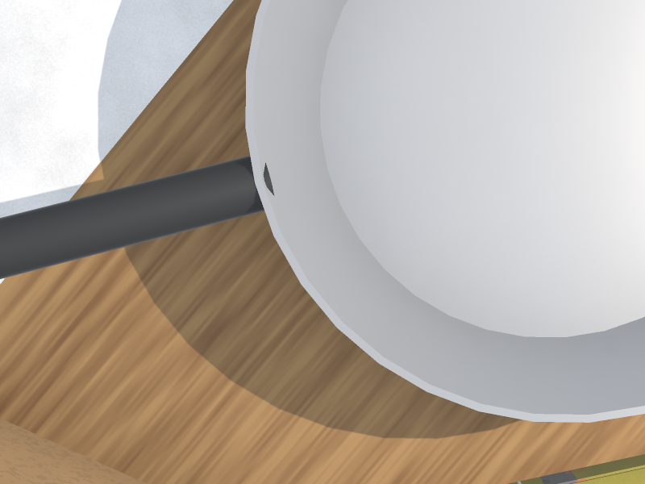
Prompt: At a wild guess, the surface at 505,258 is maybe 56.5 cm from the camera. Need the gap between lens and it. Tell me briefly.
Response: 48.5 cm from the camera.

